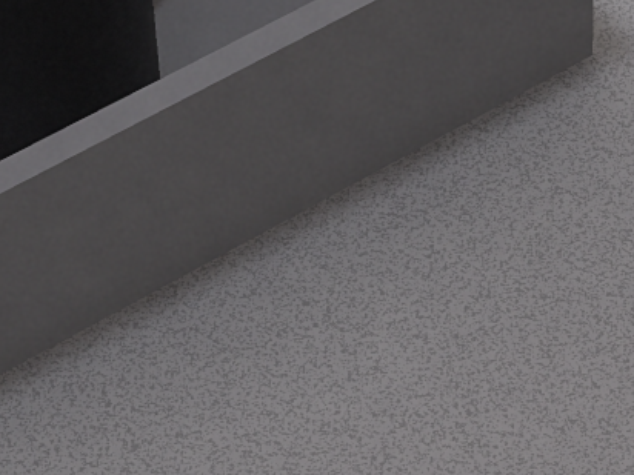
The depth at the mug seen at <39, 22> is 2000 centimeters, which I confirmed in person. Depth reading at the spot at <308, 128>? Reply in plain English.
120.9 centimeters, roughly.
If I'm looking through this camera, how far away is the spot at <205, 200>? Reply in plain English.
Depth: 119.7 centimeters.
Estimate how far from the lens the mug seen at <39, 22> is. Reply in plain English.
2000 centimeters can't be right. It looks like about 118.9 centimeters.
